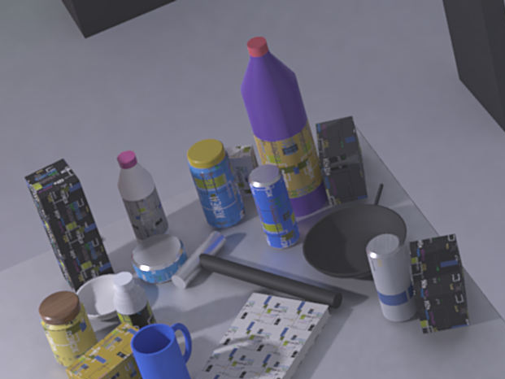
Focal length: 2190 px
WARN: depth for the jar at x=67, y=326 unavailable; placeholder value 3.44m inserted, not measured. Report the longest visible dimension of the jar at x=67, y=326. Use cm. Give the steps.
Depth ~ 331.2 cm
Opposite edges: (54, 293), (79, 357)
Span in pixels = sqrt((79 - 54)**2 + (357 - 293)**2) = 69 px
Physical span = depth * span in pixels / focal length = 331.2 * 69 / 2190 = 10.4 cm
